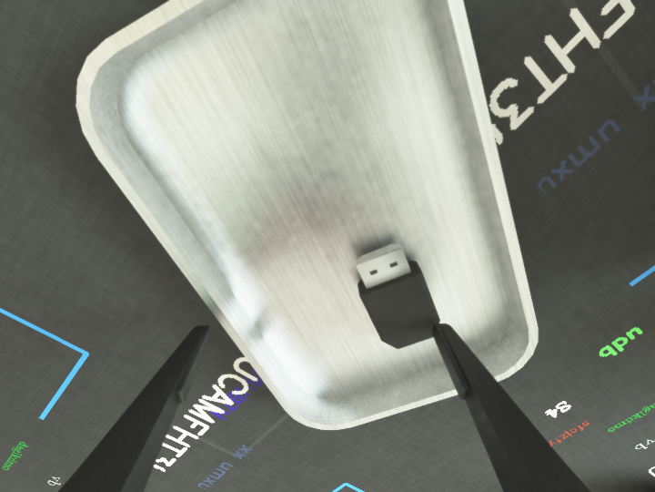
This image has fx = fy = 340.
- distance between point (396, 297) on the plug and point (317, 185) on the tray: 4 centimetres.
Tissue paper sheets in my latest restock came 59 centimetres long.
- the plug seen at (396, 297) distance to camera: 10 centimetres.
